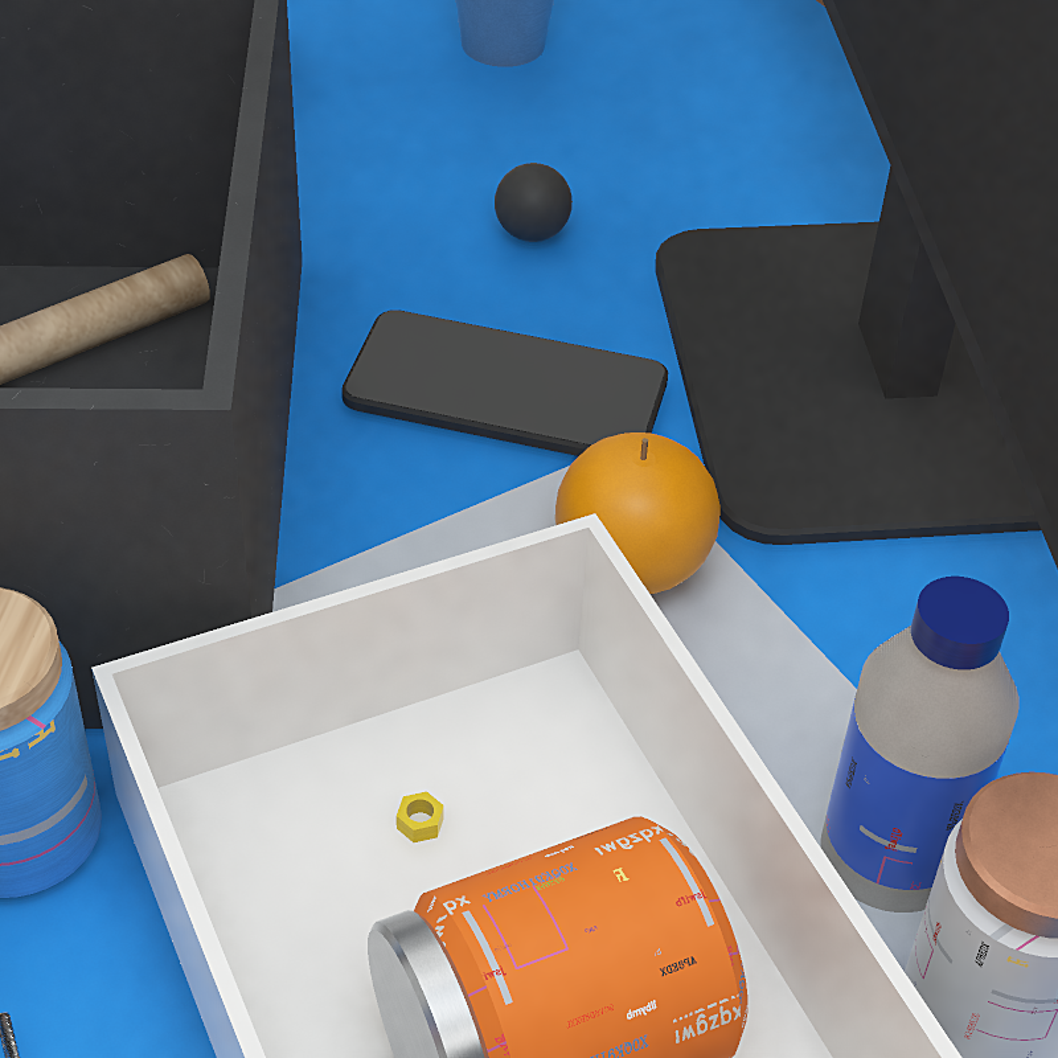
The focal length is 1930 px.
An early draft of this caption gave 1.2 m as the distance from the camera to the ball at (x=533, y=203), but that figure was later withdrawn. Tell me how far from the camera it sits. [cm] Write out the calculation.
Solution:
True size ≈ 3.9 cm
Edges: (495, 202), (571, 202)
Apparent size = 571 - 495 = 76 px
Depth = focal length · true size / apparent size = 1930 · 3.9 / 76 = 99.0 cm
